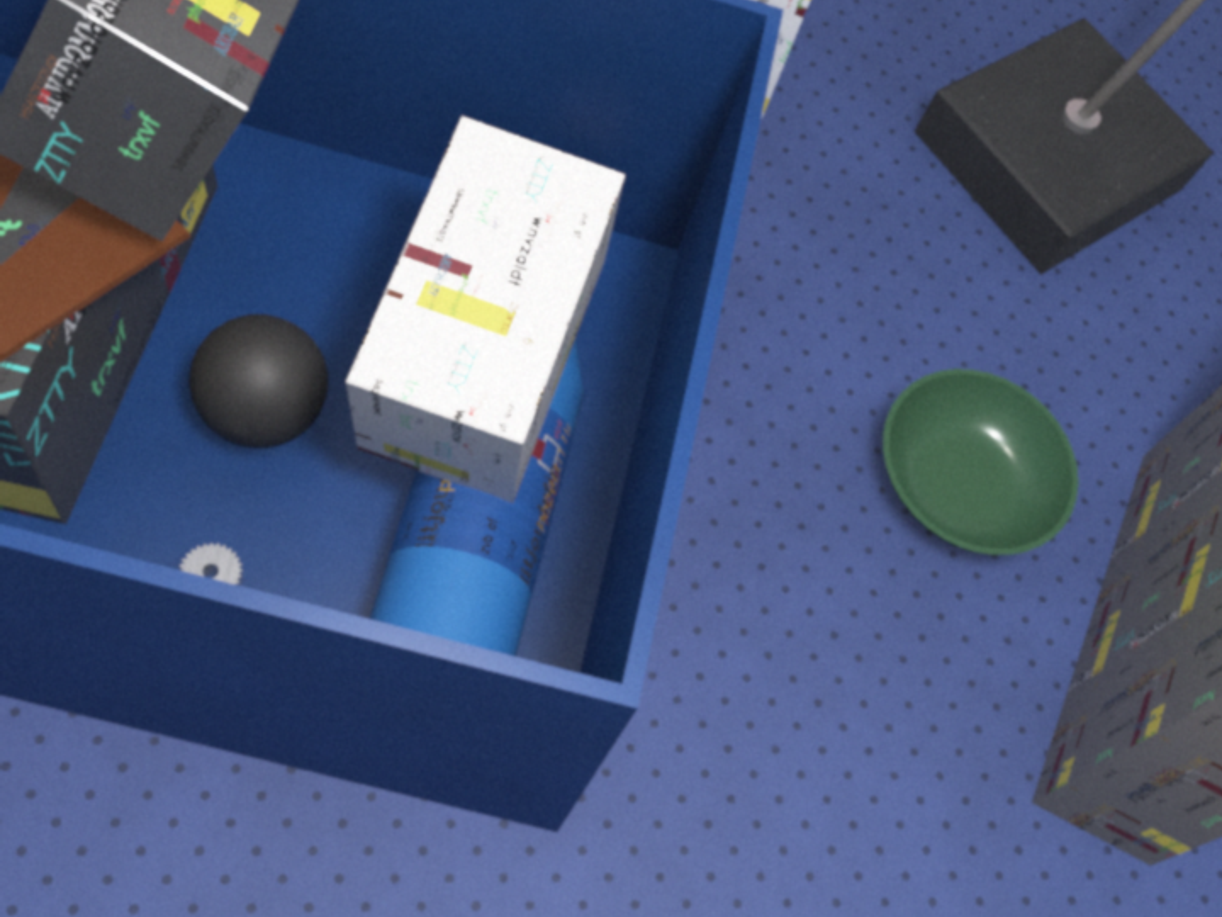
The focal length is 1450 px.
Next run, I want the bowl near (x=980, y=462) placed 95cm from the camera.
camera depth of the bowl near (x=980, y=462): 70cm
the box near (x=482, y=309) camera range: 52cm
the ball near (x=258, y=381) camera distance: 58cm
